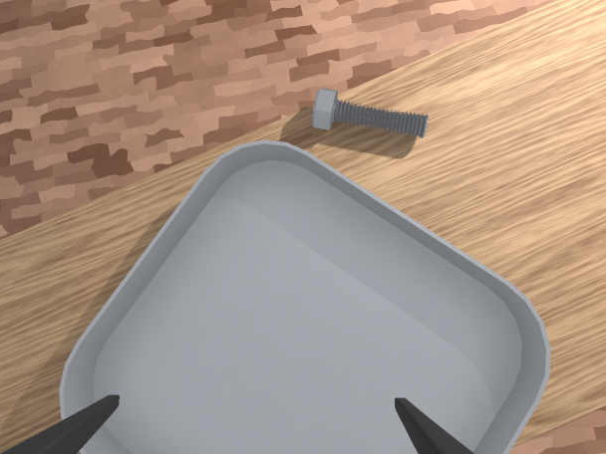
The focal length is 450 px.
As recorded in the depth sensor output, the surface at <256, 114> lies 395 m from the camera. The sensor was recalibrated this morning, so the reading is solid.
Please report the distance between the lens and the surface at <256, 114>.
I think there's been a mix-up: it looks like 395 millimetres, not 395 m.

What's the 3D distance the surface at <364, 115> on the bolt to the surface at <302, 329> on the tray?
180 millimetres

